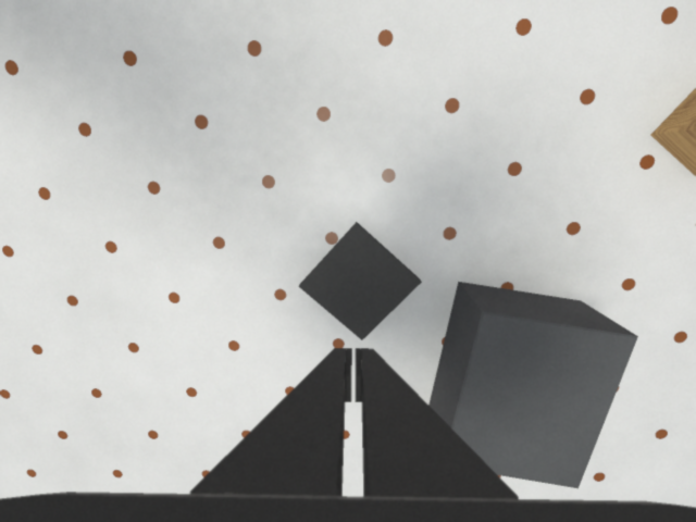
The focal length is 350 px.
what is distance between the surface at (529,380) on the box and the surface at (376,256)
0.097 metres
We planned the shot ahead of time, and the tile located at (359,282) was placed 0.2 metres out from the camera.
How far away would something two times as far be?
0.4 metres
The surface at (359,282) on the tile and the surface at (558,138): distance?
0.127 metres
